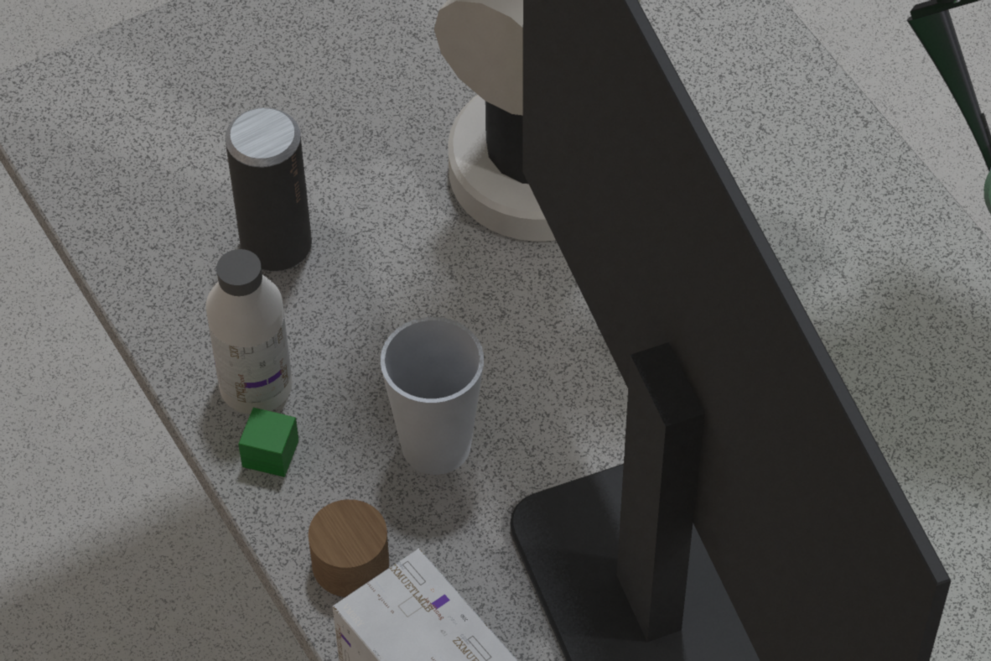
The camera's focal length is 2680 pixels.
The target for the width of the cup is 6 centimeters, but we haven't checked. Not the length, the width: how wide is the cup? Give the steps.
Distance ≈ 180.2 cm
Edges: (388, 395), (478, 395)
Span in pixels = 478 - 388 = 90 px
Real span = distance * span in pixels / focal length = 180.2 * 90 / 2680 = 6.1 cm
